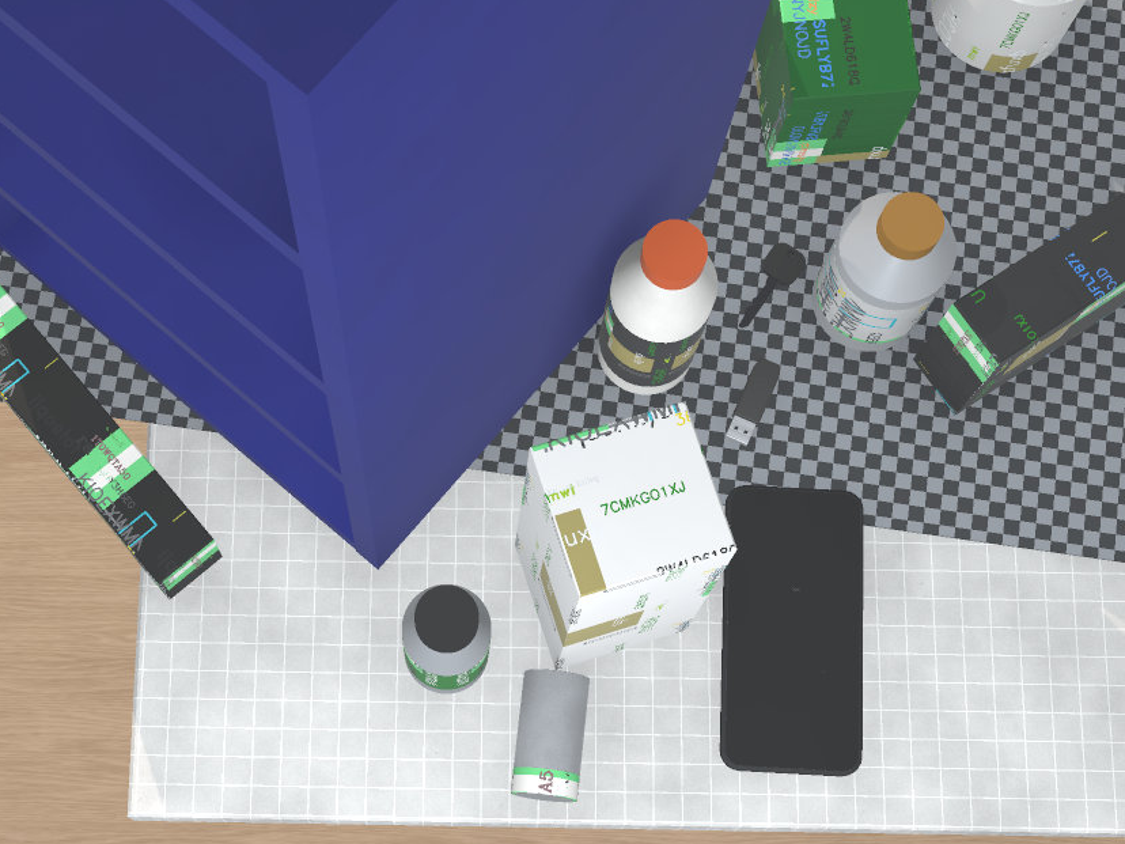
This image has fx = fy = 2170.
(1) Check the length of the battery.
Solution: Somewhere around 63 millimeters.
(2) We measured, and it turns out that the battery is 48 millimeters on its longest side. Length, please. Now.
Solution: 48 millimeters, going by the figure you gave.
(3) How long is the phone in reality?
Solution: 111 millimeters.
